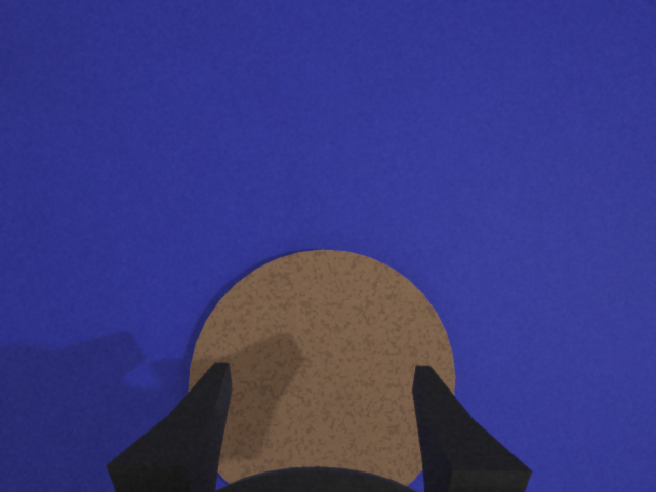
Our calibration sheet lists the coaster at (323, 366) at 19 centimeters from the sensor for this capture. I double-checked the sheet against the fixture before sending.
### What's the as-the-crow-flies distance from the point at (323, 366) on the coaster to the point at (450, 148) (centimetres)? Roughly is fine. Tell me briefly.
Straight line: 10 centimeters.

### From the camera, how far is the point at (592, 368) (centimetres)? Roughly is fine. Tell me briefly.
21 centimeters from the camera.

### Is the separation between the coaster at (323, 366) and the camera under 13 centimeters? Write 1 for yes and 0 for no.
0

